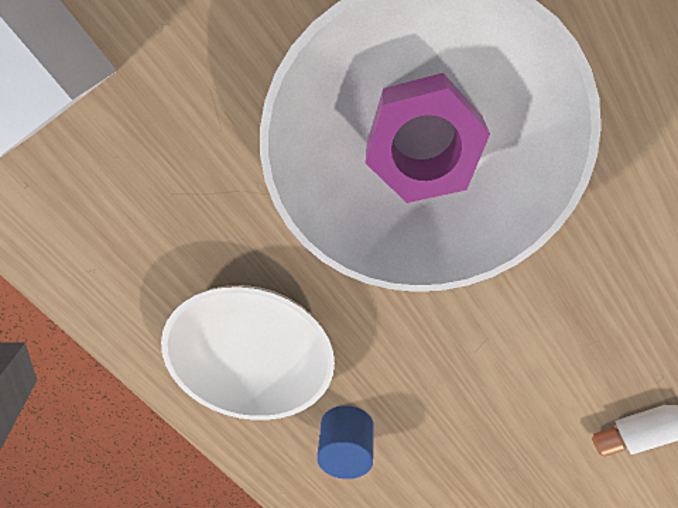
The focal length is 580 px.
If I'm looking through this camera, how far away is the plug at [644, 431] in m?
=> The depth is 0.285 m.
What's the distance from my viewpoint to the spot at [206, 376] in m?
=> 0.291 m.
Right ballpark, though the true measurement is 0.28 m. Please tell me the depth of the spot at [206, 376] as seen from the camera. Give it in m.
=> The stated value is 0.28 m.
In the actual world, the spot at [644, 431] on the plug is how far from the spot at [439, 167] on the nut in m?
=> It comes to 0.168 m.
